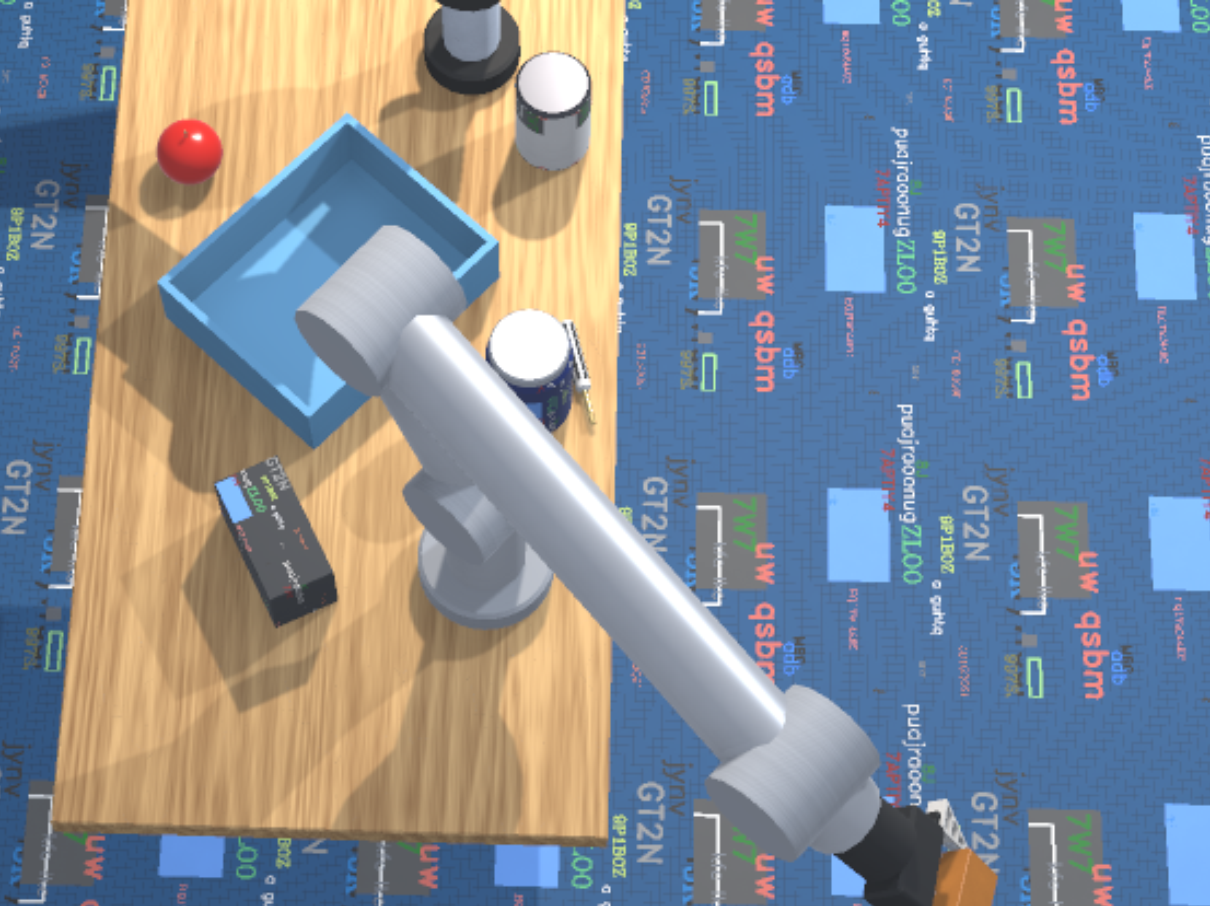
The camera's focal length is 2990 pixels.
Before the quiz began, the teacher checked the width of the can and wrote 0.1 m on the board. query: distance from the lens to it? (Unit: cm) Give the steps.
Actual span: about 10.0 cm (your figure)
Edge pixels: (515, 111), (589, 111)
Span in pixels = 589 - 515 = 74 px
Distance = focal length * actual span / span in pixels = 2990 * 10.0 / 74 = 404.1 cm
